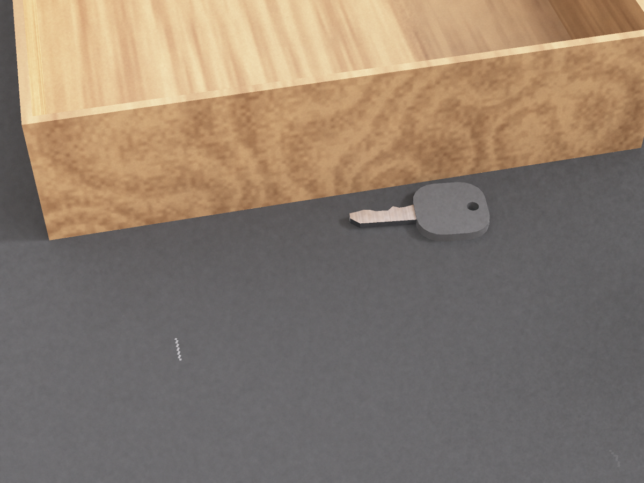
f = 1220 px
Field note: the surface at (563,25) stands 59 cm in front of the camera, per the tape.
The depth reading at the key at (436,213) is 50.1 cm.
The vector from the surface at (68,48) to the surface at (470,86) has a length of 20.5 cm.
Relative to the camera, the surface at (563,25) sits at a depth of 59 cm.
